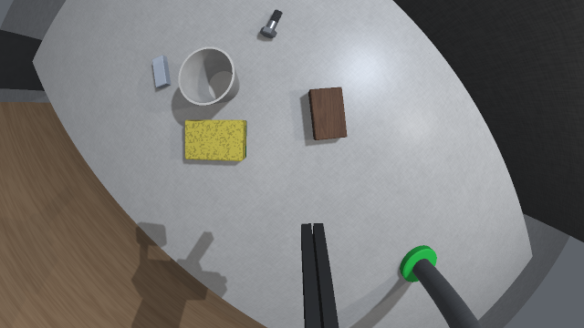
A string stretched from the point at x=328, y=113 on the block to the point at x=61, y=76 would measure 66 centimeters.
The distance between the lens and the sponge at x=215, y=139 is 35 centimeters.
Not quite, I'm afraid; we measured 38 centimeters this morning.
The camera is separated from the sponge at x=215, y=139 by 38 centimeters.
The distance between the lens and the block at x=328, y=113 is 38 centimeters.
